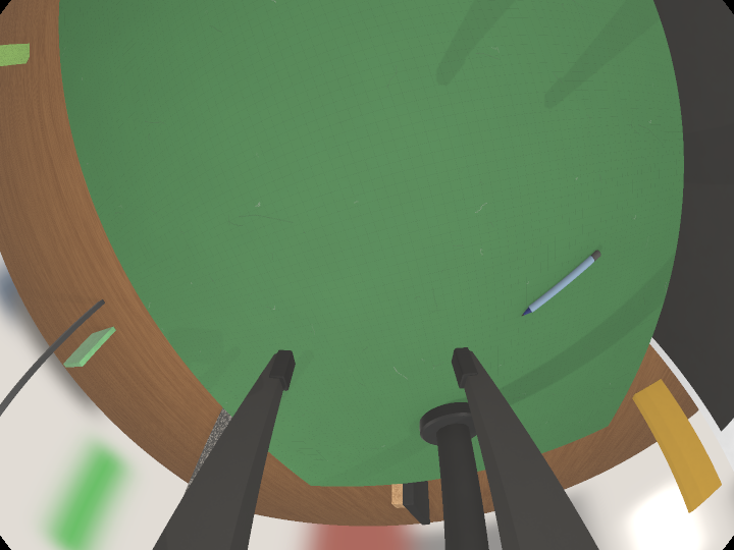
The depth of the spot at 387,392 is 12.5in.
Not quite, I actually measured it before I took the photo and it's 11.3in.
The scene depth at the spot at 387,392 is 11.3in.
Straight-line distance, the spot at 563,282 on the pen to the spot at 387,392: 8.3in.
